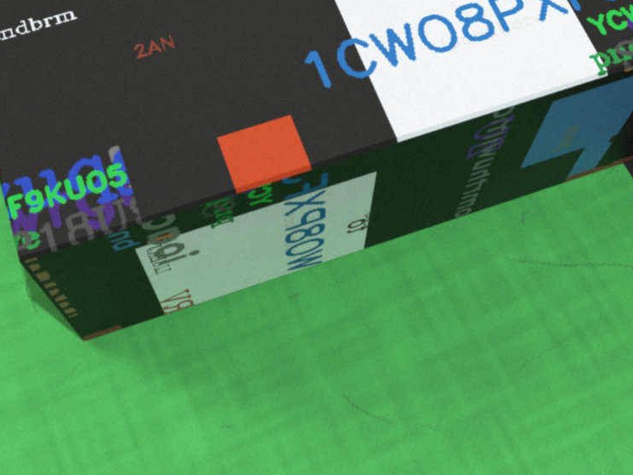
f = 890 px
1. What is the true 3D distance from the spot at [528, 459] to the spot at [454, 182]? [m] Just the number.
0.069
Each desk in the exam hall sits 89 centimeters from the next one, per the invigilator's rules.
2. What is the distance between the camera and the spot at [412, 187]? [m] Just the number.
0.21
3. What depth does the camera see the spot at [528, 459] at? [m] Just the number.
0.217
